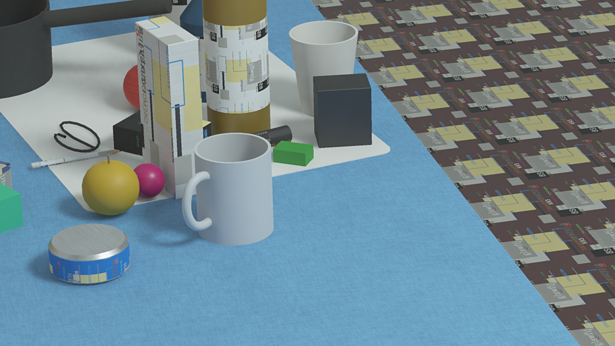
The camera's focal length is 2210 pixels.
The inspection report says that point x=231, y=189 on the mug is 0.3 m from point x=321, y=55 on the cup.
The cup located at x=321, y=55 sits 2.26 m from the camera.
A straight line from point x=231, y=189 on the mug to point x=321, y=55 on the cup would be 0.3 m long.
